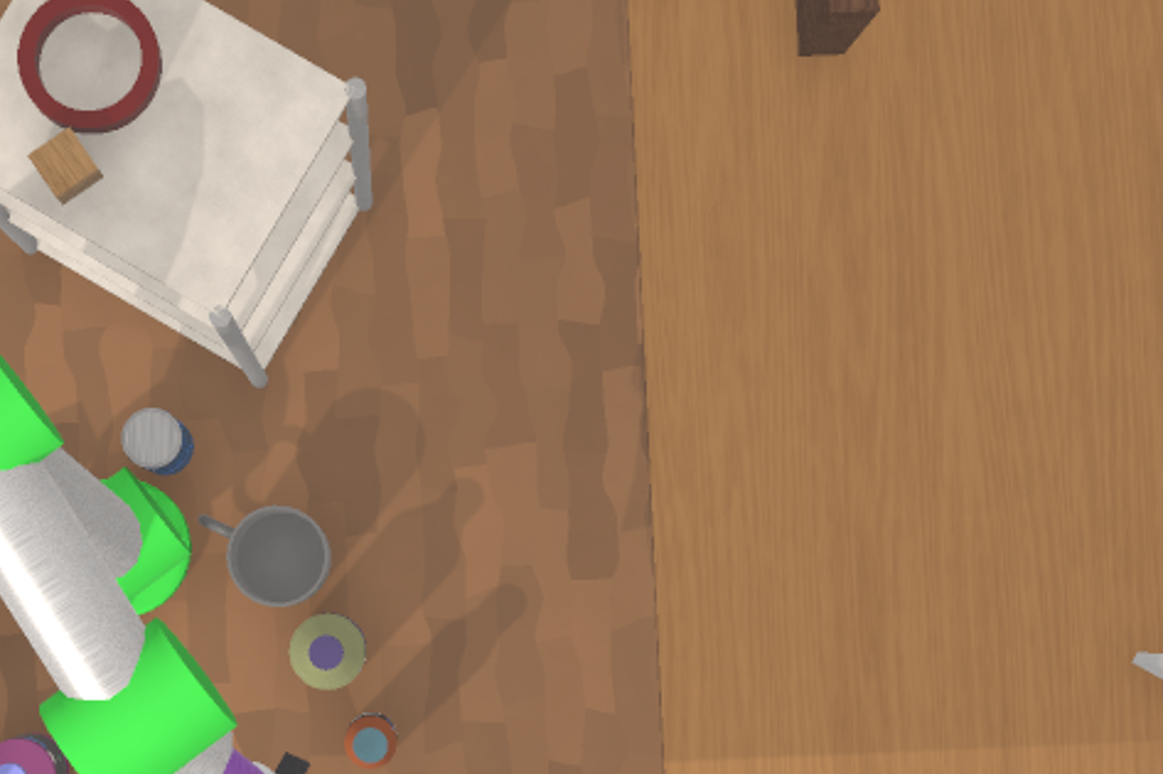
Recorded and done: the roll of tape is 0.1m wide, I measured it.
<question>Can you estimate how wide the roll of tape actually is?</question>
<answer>0.1m</answer>
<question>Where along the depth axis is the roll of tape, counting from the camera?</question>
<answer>1.76m</answer>
